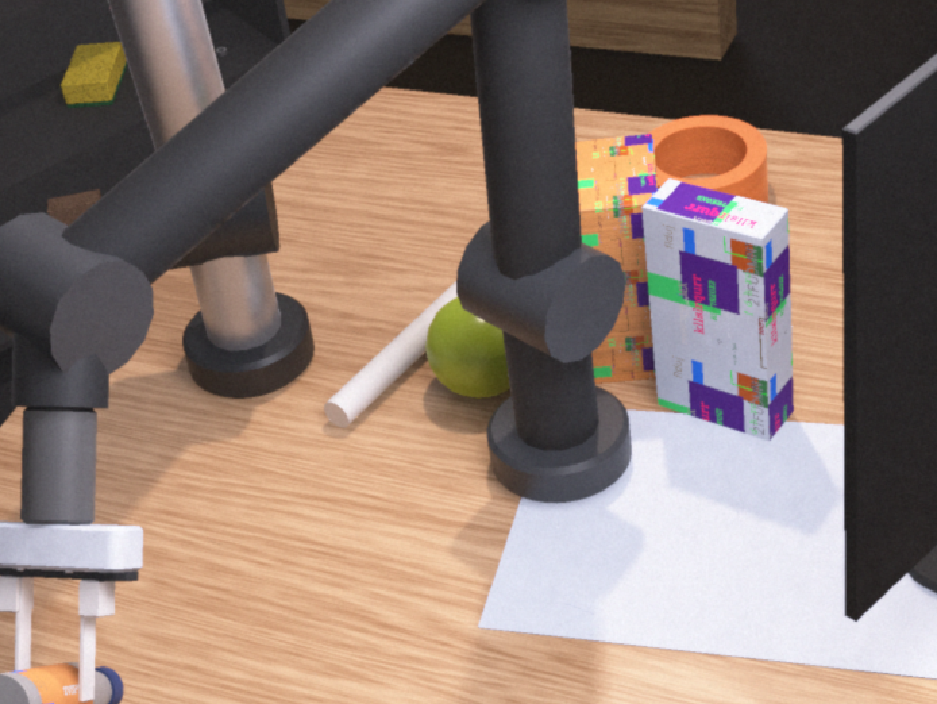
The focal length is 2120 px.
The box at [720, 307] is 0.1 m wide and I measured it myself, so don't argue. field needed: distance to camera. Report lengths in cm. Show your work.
Actual size = 10.0 cm, as given
Edge pixels: (651, 311), (790, 308)
Apparent size = √((790 - 651)² + (311 - 308)²) = 139 px
Depth = focal length × actual size / apparent size = 2120 × 10.0 / 139 = 152.5 cm
